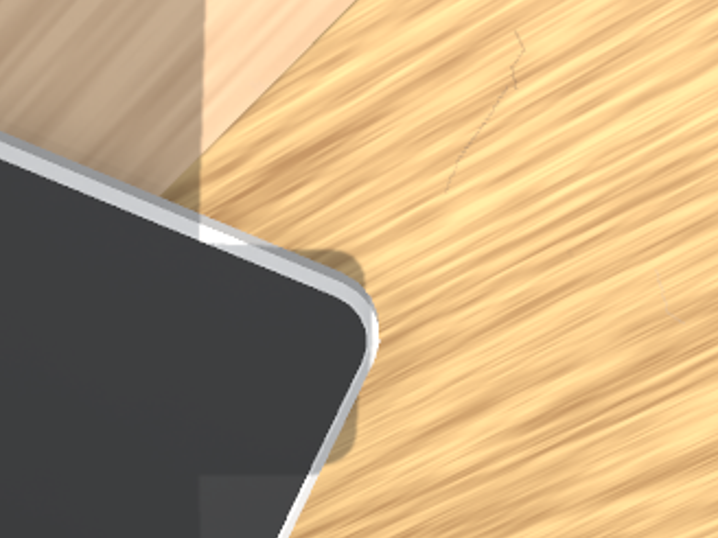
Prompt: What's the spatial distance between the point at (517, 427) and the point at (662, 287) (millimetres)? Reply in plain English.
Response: approx 34 mm

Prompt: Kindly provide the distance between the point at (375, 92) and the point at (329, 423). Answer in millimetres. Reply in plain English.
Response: Just about 52 mm.

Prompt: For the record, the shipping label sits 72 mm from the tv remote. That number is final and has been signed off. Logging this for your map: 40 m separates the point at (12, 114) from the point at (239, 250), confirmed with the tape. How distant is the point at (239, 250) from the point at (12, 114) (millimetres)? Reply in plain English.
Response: About 40 mm, going by the photo. Is 40 m a typo?

